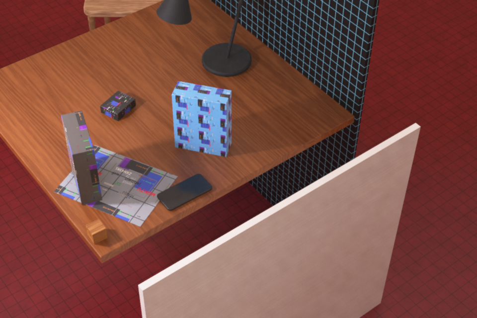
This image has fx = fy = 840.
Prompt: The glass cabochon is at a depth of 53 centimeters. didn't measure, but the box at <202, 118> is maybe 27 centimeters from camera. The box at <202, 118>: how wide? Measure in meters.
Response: 0.17

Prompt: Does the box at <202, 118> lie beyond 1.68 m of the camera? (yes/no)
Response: Yes

